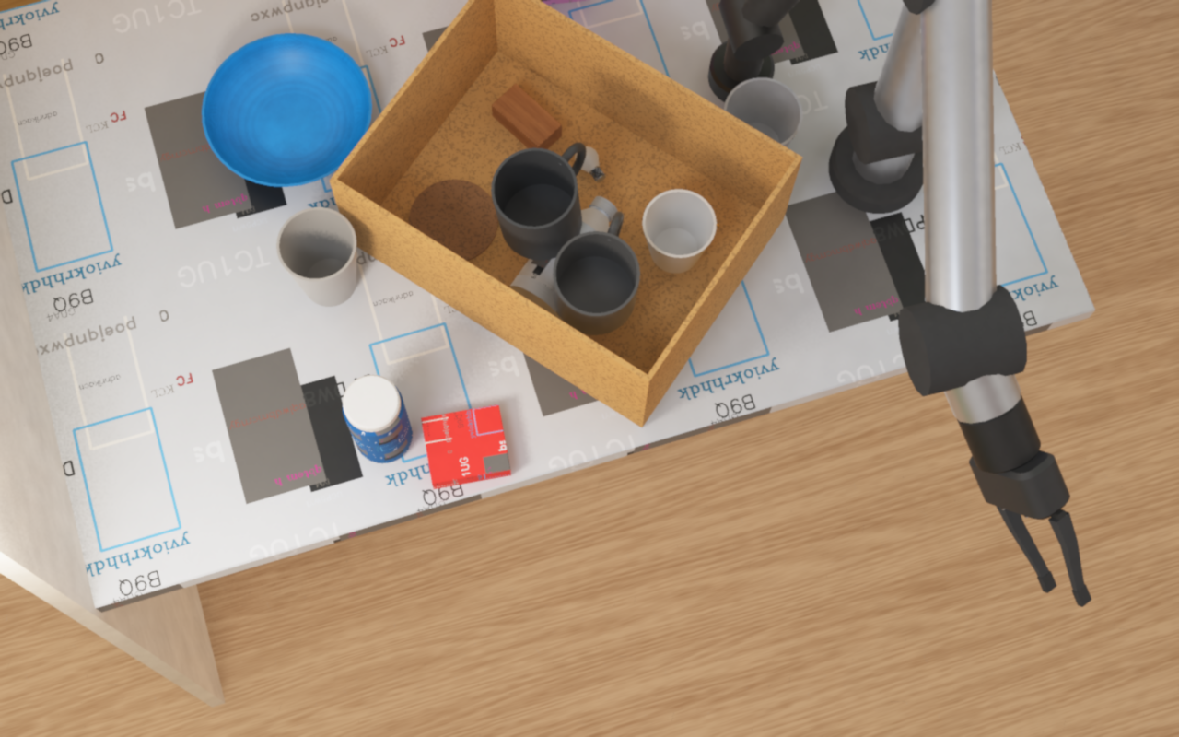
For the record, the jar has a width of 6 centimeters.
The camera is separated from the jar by 173 centimeters.
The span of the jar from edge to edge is 6 centimeters.
